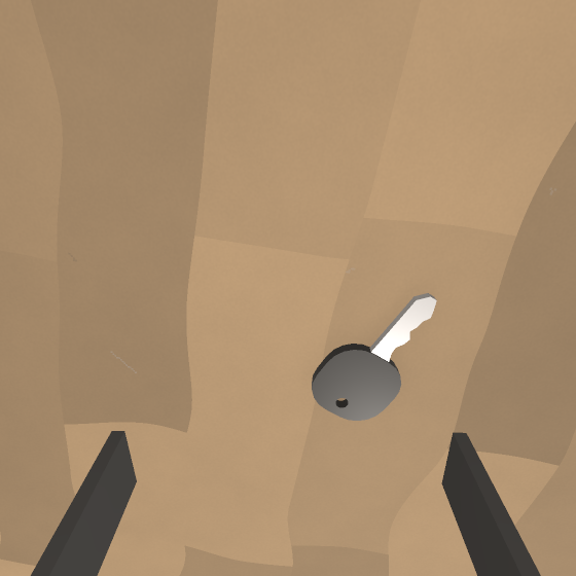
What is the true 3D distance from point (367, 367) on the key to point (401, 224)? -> approximately 0.04 m
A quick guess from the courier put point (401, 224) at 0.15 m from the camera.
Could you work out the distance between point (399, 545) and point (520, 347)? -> approximately 0.1 m
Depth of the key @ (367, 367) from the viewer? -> approximately 0.12 m
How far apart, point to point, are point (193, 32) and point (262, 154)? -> approximately 0.03 m
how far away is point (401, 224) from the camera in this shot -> approximately 0.1 m
